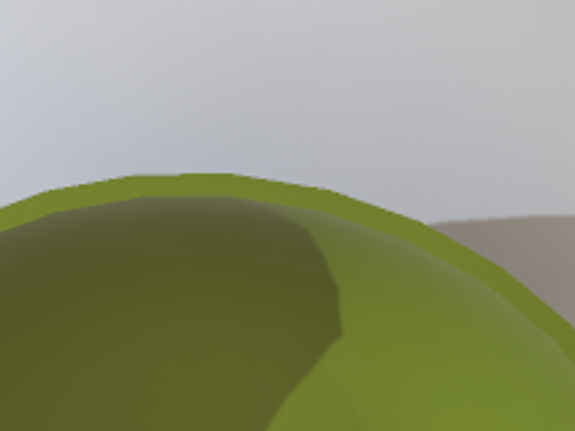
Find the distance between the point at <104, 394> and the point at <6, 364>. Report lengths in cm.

~2cm

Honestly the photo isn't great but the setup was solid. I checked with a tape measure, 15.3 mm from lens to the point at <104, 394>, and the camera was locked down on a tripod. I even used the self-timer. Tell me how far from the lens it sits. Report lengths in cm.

Roughly 15.3cm. The 15.3 mm figure must have the wrong number or unit.

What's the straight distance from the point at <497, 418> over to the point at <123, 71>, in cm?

8.8cm

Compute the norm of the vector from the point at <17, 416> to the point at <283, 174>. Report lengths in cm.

About 6.7cm, straight-line.

